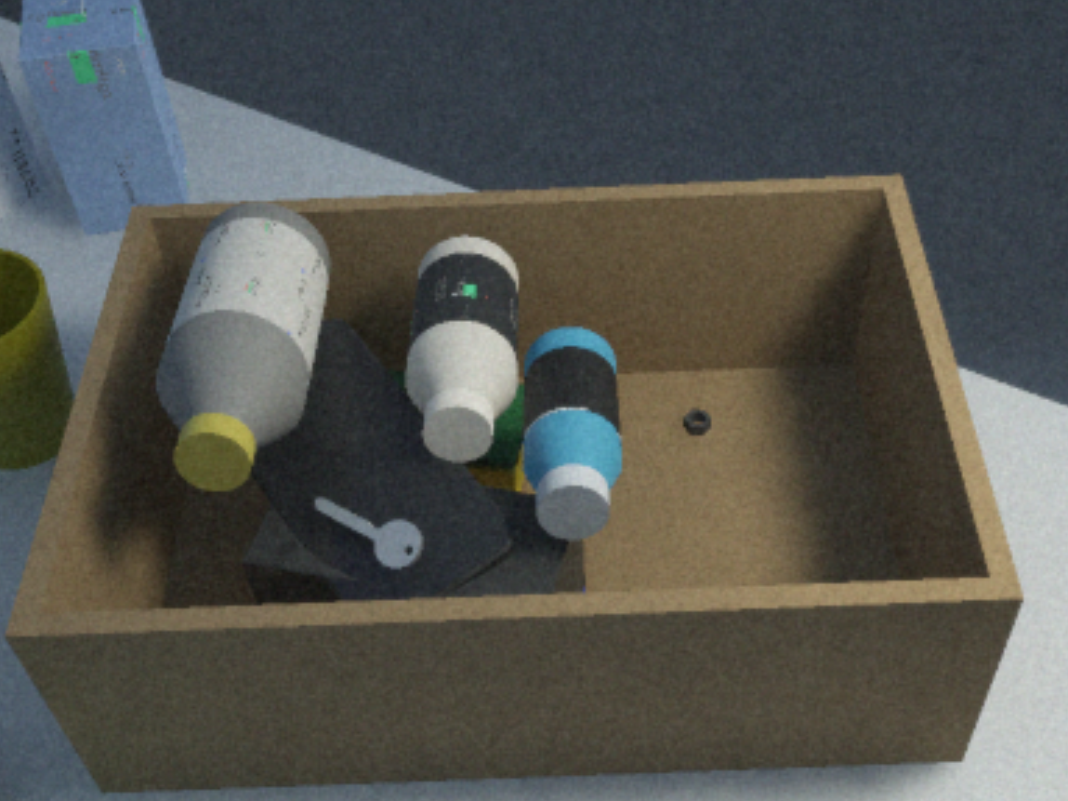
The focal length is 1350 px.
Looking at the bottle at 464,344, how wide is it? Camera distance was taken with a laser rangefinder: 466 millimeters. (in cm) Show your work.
Distance from the camera ~ 46.6 cm, as given
Endpoints: (412, 343), (517, 355)
Apparent span = sqrt((517 - 412)**2 + (355 - 343)**2) = 106 px
Actual span = distance from the camera * apparent span / focal length = 46.6 * 106 / 1350 = 3.7 cm
